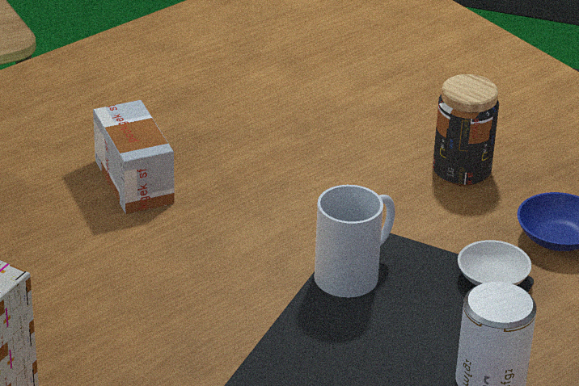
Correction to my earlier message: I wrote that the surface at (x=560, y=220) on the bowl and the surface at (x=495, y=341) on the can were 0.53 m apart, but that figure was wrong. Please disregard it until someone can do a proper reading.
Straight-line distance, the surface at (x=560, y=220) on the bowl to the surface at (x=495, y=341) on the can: 0.35 m.
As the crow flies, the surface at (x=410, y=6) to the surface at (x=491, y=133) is 0.44 m.
